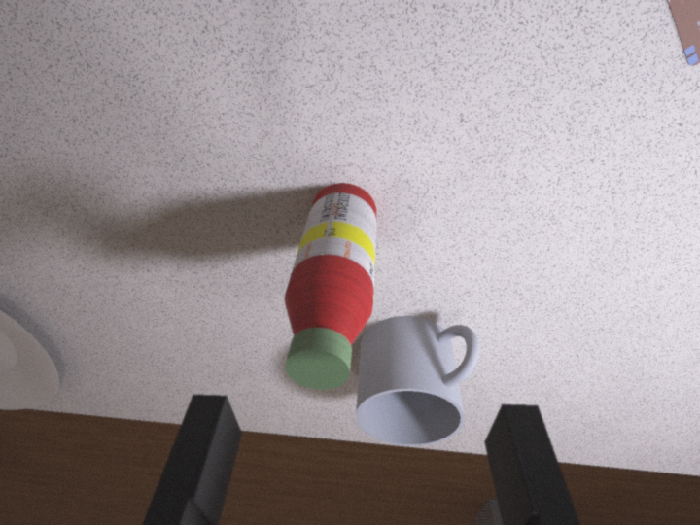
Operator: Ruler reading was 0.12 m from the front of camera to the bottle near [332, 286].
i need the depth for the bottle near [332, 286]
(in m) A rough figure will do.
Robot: The stated value is 0.12 m.
